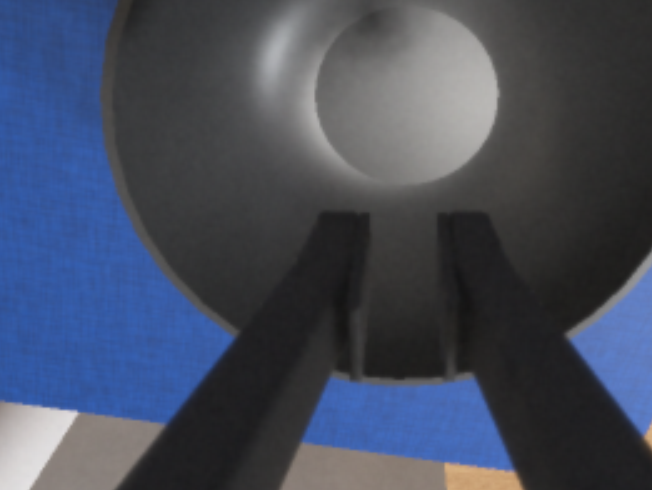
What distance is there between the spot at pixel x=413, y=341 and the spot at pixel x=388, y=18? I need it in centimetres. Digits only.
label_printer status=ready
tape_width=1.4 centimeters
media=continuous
11.1
